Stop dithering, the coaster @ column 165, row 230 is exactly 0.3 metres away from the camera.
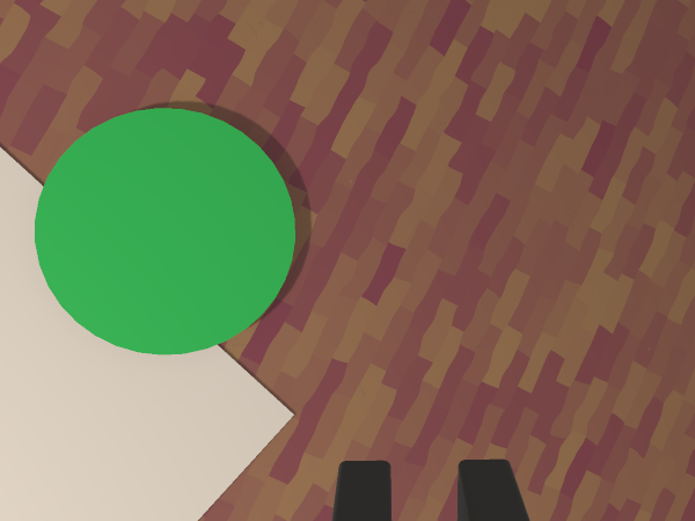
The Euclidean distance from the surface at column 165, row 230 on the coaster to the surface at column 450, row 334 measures 0.155 metres.
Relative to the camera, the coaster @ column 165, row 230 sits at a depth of 0.3 metres.
